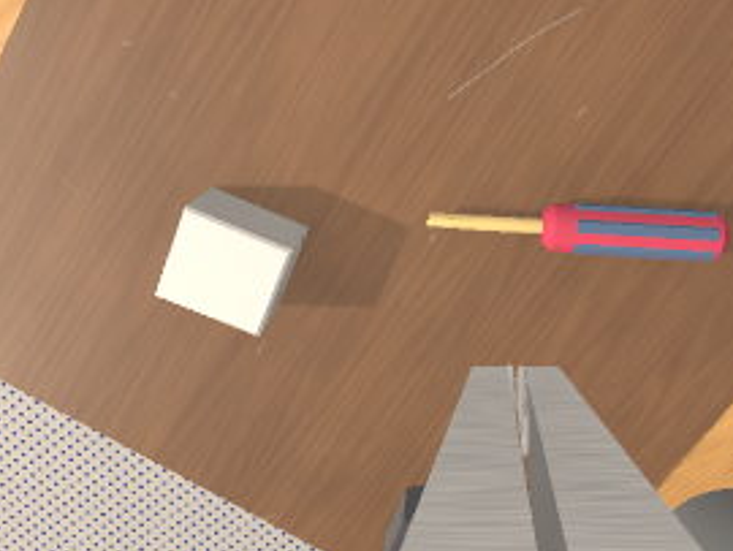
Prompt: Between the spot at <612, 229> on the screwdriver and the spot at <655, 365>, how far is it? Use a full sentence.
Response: As the crow flies, the spot at <612, 229> on the screwdriver to the spot at <655, 365> is 2.5 inches.

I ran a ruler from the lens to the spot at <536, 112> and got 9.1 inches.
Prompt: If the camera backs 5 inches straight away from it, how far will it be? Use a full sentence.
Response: It works out to 14.1 inches.

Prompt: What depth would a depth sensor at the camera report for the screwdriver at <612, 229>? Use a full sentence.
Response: Relative to the camera, the screwdriver at <612, 229> sits at a depth of 8.8 inches.

